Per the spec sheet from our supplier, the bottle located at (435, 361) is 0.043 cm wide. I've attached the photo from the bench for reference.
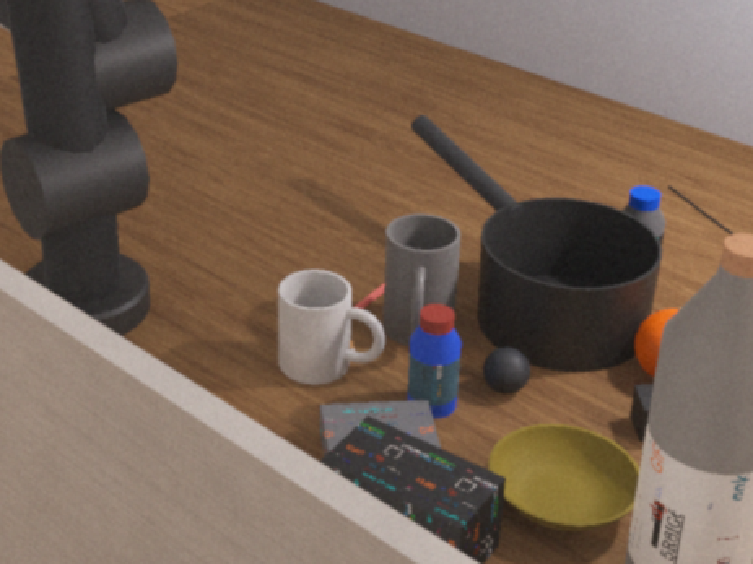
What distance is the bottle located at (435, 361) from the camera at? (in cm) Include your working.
0.043 cm can't be right, so I'll go by the picture.
Real span ≈ 4.3 cm
Edges: (410, 360), (459, 362)
Span in pixels = √((459 - 410)² + (362 - 360)²) = 49 px
Focal length ≈ 1340 px
Distance from the camera = focal length · real span / span in pixels = 1340 · 4.3 / 49 = 117.6 cm
